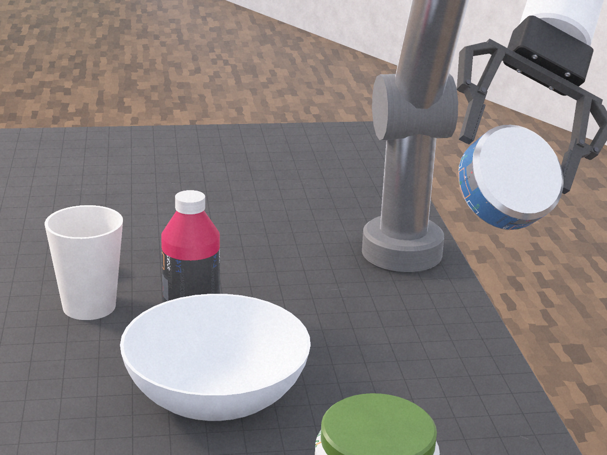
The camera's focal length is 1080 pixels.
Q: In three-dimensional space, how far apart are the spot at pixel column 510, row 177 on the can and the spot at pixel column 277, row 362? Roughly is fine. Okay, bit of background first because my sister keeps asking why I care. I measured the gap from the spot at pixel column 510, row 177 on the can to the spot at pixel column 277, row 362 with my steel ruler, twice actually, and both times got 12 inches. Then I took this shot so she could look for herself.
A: 12 inches
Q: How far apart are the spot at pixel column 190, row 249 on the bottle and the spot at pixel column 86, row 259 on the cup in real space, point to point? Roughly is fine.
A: about 4 inches
